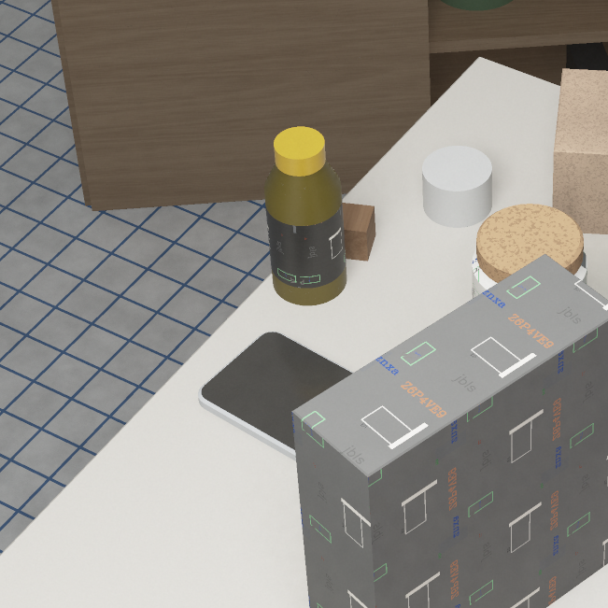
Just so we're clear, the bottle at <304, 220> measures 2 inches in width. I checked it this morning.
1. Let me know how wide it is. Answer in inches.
2
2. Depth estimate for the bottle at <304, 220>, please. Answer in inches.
62
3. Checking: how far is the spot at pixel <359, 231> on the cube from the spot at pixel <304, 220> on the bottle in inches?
3
